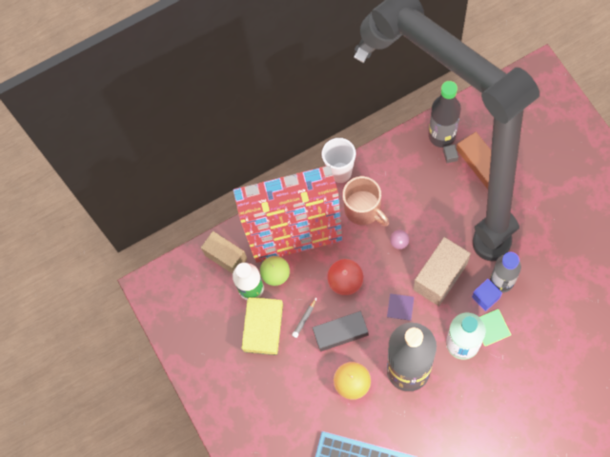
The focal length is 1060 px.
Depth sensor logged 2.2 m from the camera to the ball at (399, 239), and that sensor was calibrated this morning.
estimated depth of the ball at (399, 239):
2.2 m
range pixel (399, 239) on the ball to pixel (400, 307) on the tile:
0.14 m
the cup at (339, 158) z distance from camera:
2.28 m
